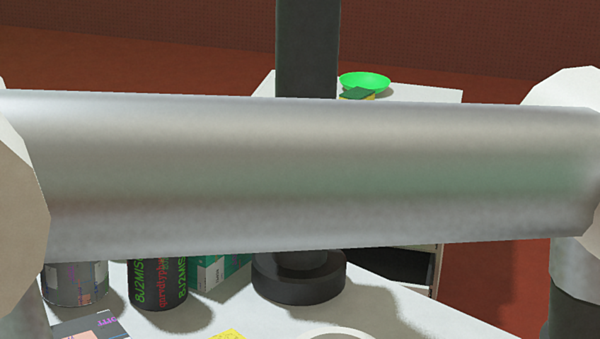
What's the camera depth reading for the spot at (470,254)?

2.736 m.

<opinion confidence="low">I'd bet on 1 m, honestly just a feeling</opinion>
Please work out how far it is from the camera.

2.736 m.

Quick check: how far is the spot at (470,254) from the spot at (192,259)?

1.825 m.

